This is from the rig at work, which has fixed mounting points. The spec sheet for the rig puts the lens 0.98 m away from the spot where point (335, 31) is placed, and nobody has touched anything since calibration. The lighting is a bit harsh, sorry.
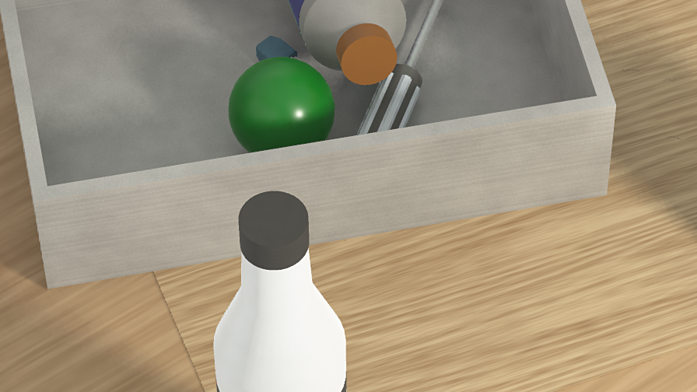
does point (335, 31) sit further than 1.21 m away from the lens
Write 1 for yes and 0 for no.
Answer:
0
